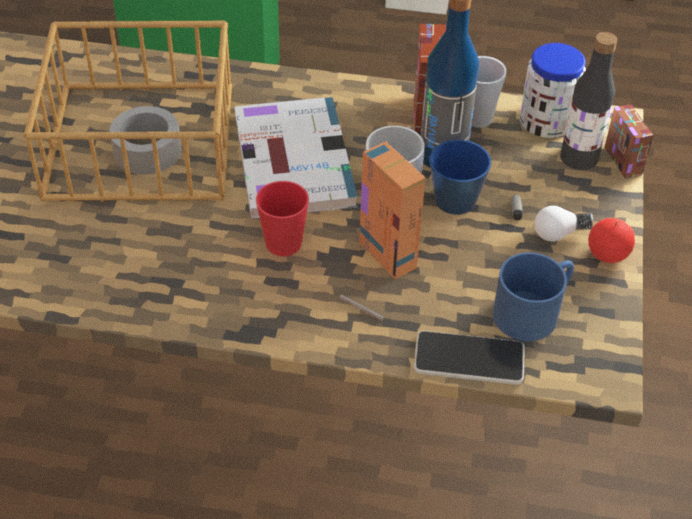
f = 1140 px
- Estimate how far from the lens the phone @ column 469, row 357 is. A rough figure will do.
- 1.5 m
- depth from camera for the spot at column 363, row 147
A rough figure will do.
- 1.8 m
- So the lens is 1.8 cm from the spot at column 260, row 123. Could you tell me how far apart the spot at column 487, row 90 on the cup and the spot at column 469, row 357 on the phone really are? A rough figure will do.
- 0.5 m
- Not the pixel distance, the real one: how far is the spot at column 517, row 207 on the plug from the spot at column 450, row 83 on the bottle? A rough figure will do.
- 0.2 m
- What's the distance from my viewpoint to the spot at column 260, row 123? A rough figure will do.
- It looks closer to 1.8 m, so I'd double-check that 1.8 cm.
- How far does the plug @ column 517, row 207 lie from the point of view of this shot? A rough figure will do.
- 1.7 m
